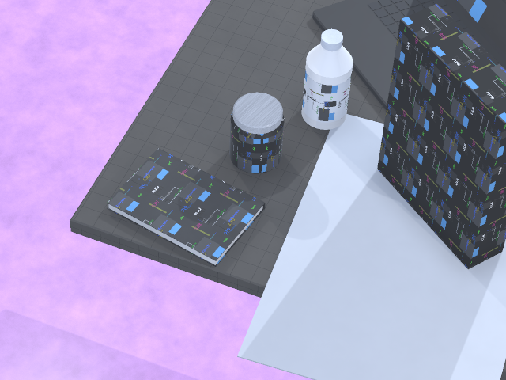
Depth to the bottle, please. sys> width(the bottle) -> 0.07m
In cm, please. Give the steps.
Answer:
True span = 7.0 cm (your figure)
Edge pixels: (304, 77), (350, 81)
Span in the image = sqrt((350 - 304)^2 + (81 - 77)^2) = 46 px
Focal length ≈ 1420 px
Depth = focal length * true span / span in the image = 1420 * 7.0 / 46 = 216.1 cm
